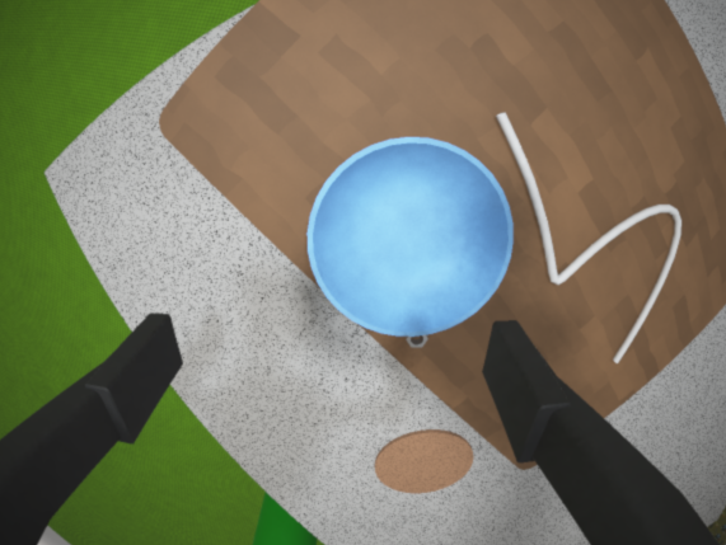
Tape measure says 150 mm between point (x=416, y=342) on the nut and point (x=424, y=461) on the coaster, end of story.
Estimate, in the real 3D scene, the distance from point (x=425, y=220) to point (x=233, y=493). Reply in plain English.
In the real scene, point (x=425, y=220) and point (x=233, y=493) are separated by 2210 mm, point to point.
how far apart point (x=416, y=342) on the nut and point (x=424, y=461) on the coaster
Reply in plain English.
Between point (x=416, y=342) on the nut and point (x=424, y=461) on the coaster, the distance is 150 mm.
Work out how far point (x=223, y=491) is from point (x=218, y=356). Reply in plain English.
Measured in 3D, the distance from point (x=223, y=491) to point (x=218, y=356) is 2061 mm.
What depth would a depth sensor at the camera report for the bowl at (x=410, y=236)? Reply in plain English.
Along the camera's viewing axis, the bowl at (x=410, y=236) is 255 mm out.
